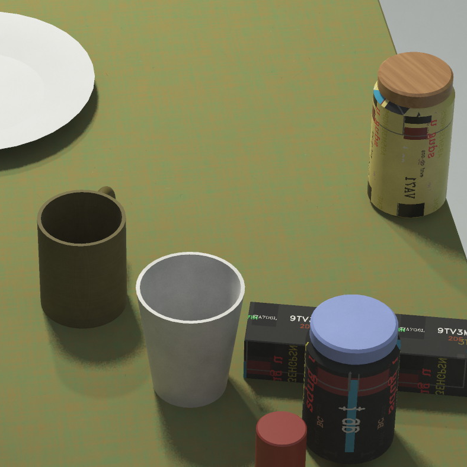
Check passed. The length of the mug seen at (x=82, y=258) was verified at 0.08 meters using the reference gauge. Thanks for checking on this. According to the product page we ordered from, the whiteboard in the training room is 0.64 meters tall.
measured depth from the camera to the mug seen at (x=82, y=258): 1.46 meters
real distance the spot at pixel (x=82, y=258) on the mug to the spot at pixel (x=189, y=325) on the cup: 0.1 meters
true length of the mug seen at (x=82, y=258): 0.08 meters
